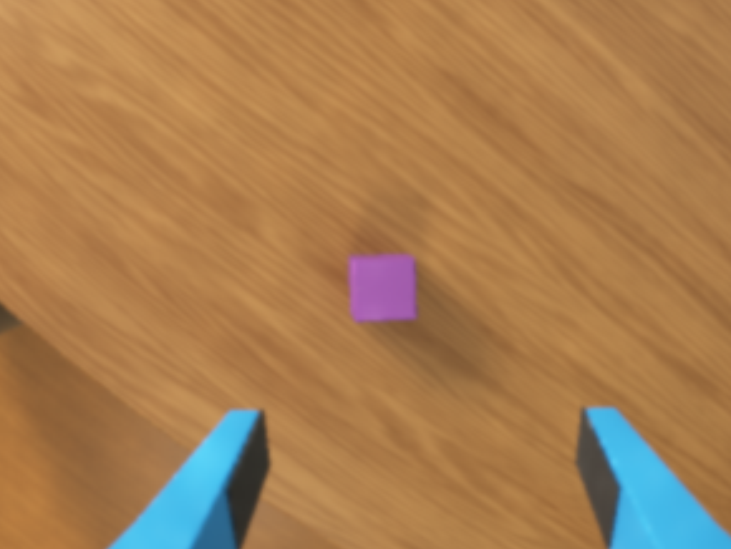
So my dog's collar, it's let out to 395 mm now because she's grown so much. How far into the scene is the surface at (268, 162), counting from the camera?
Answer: Roughly 397 mm.
